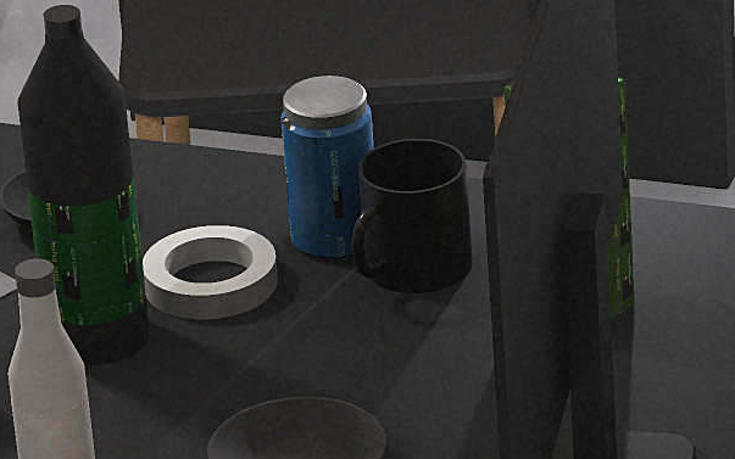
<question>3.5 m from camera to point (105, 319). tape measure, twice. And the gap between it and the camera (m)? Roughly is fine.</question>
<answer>3.5 m</answer>
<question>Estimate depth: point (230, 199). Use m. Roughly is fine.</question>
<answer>3.7 m</answer>
